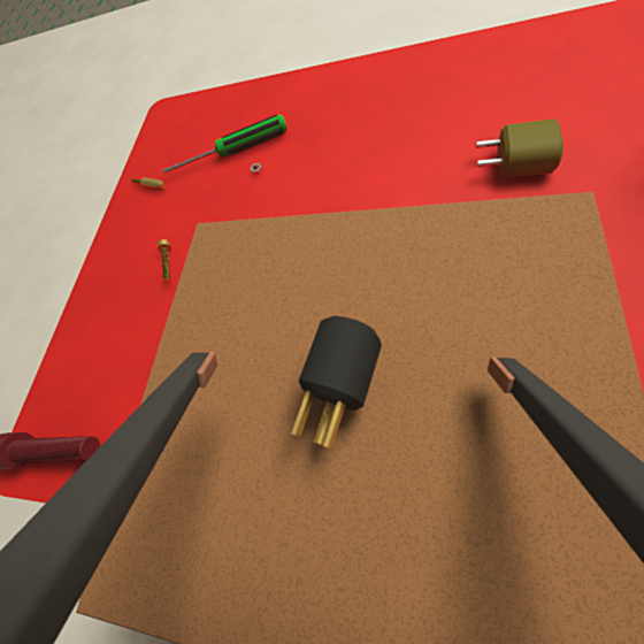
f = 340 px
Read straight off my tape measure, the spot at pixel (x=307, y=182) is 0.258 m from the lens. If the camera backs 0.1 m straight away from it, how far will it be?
0.358 m
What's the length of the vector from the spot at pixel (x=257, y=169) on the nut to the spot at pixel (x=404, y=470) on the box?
about 0.247 m
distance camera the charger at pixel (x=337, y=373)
about 0.104 m
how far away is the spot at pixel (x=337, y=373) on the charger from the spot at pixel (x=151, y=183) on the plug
about 0.278 m
